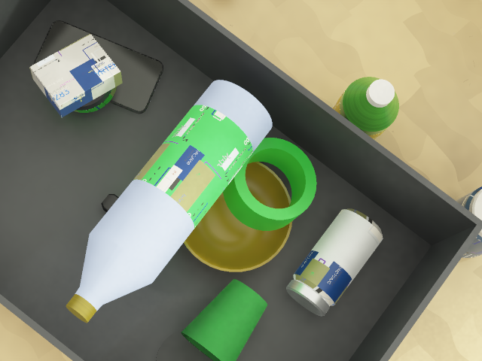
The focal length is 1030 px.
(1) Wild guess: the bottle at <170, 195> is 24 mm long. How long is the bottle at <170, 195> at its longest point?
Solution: About 315 mm
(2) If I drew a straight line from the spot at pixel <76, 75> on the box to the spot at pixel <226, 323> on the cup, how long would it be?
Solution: About 344 mm
